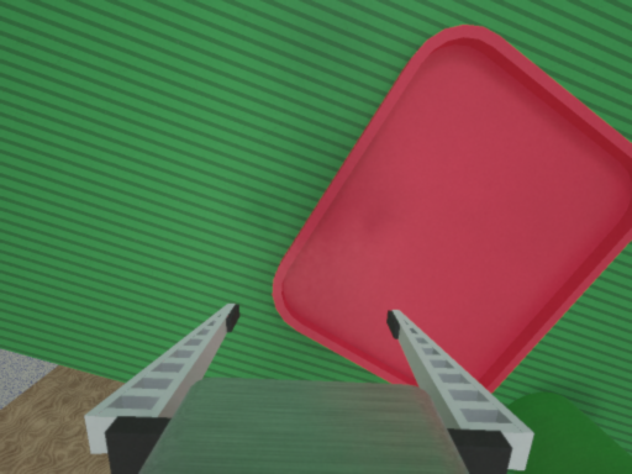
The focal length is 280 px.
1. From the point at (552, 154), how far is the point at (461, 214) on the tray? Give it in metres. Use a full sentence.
The vector from the point at (461, 214) on the tray to the point at (552, 154) has a length of 0.082 m.
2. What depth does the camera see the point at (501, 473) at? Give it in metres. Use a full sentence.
The camera sees the point at (501, 473) at a depth of 0.073 m.
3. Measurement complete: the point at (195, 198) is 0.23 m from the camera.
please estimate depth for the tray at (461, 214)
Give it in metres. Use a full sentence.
The depth of the tray at (461, 214) is 0.233 m.
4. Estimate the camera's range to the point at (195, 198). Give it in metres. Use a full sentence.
Measured from the camera, the point at (195, 198) is 0.23 m away.
